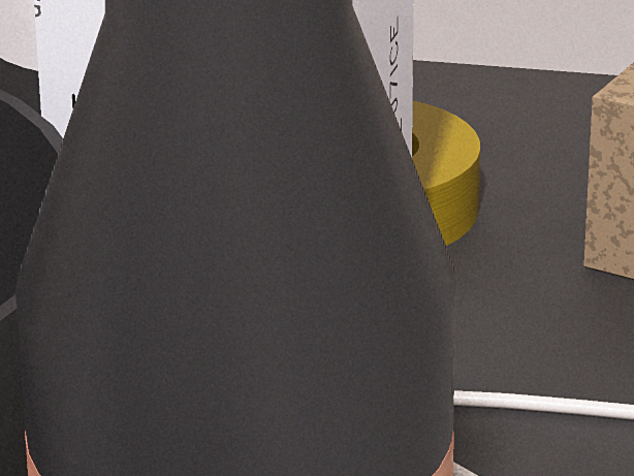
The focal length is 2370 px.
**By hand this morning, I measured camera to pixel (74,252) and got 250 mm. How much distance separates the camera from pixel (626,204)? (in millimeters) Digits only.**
497

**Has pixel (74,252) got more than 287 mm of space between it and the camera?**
no

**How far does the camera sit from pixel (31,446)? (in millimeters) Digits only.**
267

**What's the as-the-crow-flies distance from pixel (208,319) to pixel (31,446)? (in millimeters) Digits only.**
35

